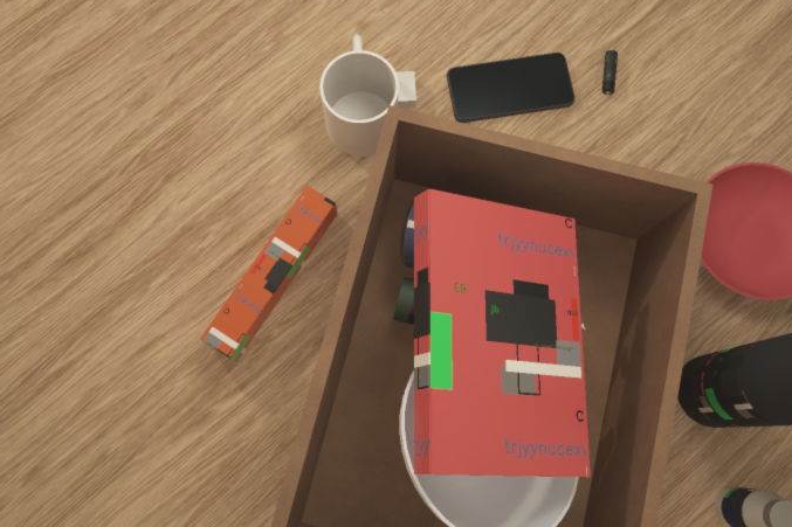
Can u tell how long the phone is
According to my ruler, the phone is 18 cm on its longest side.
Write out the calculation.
Real size = 18.0 cm (given)
So the length is 18.0 cm.
